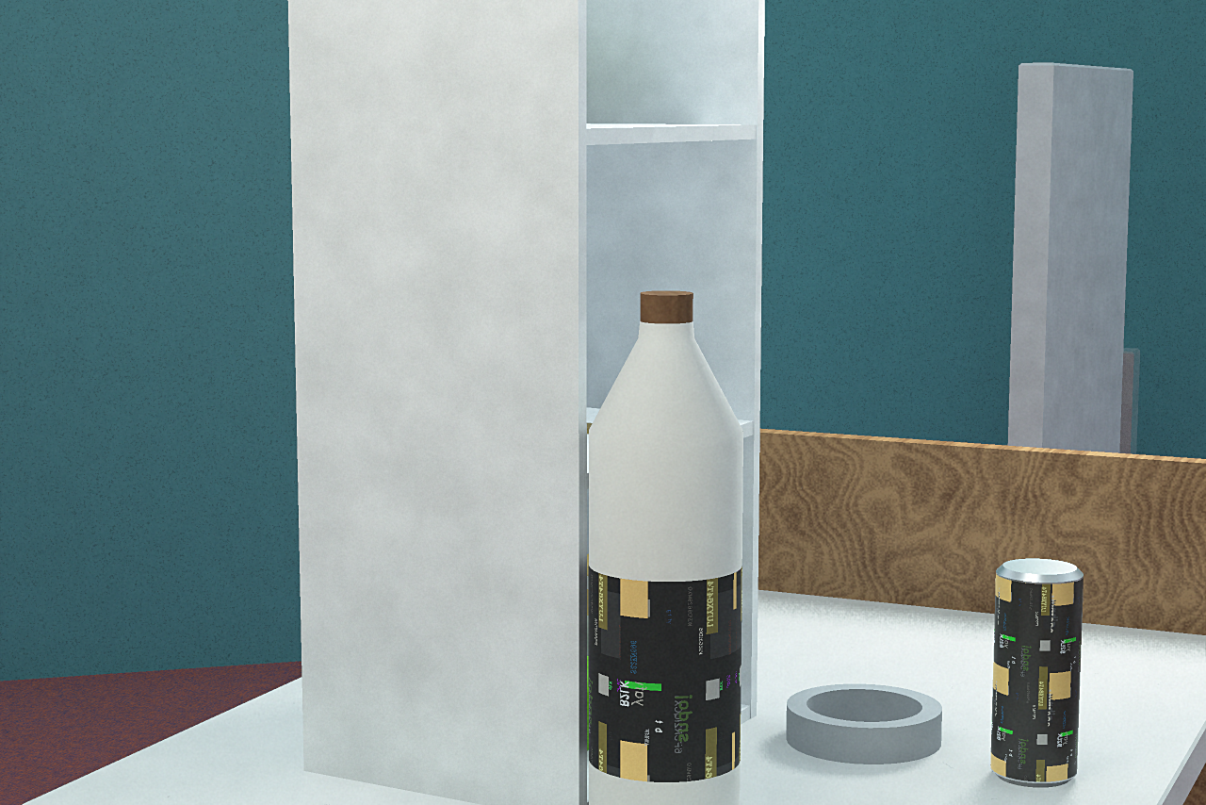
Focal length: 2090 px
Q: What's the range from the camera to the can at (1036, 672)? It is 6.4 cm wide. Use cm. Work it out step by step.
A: Actual span = 6.4 cm (as stated)
Endpoints: (993, 672), (1080, 674)
Span in pixels = √((1080 − 993)² + (674 − 672)²) = 87 px
Distance from the camera = focal length × actual span ÷ span in pixels = 2090 × 6.4 ÷ 87 = 153.7 cm
